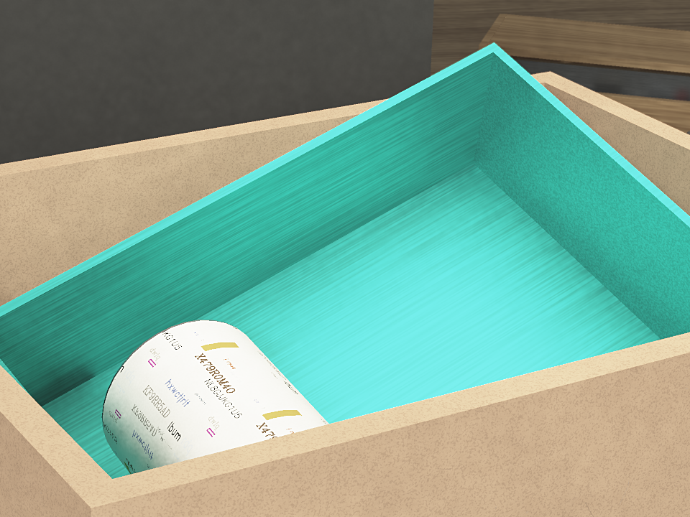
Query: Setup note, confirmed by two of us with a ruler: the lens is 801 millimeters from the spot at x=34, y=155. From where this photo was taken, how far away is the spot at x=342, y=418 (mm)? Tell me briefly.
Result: The camera depth at the spot at x=342, y=418 is 650 millimeters.
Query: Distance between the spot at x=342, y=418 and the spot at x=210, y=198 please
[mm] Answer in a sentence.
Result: Between the spot at x=342, y=418 and the spot at x=210, y=198, the distance is 84 millimeters.
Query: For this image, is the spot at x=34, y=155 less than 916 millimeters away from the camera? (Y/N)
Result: Y
